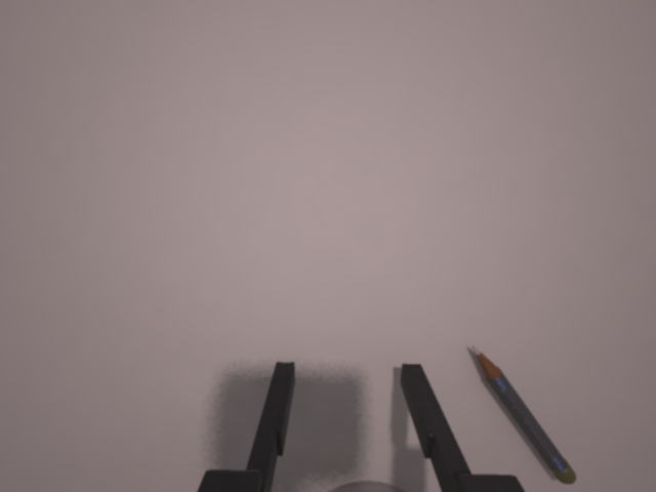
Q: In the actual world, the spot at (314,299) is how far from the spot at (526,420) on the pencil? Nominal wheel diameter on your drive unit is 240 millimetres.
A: 135 millimetres.
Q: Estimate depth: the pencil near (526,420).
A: 139 millimetres.
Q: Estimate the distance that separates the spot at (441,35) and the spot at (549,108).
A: 86 millimetres.
